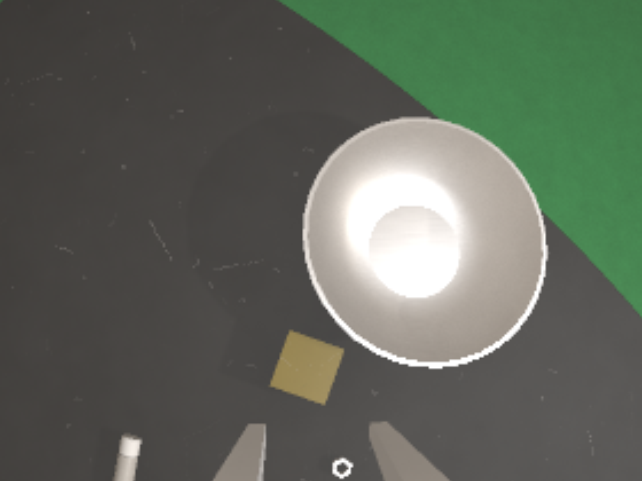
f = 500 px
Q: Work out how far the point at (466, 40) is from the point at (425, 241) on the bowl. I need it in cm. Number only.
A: 120.6
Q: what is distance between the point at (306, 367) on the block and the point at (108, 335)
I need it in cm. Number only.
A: 15
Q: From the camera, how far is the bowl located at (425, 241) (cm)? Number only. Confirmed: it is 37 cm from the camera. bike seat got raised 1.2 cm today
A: 37
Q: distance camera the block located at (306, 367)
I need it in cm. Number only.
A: 32.5
